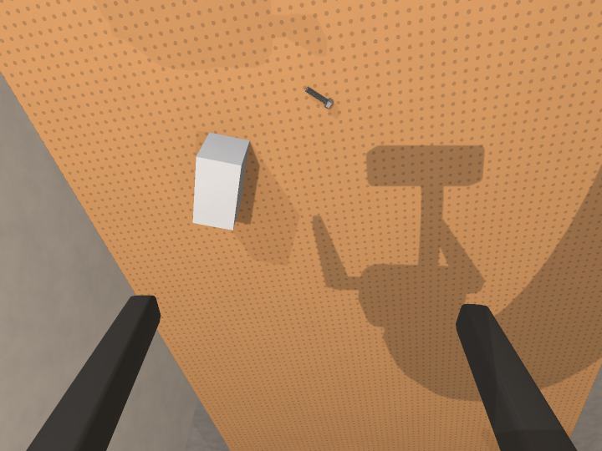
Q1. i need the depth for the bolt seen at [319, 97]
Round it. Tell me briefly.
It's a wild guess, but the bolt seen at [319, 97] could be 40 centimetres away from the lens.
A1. Maybe 33 centimetres.

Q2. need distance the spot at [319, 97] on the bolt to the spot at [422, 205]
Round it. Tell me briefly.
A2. Around 15 centimetres, point to point.

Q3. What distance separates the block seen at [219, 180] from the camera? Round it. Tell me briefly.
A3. 33 centimetres from the camera.

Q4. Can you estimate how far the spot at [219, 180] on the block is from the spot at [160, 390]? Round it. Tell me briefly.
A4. The distance is about 105 centimetres.

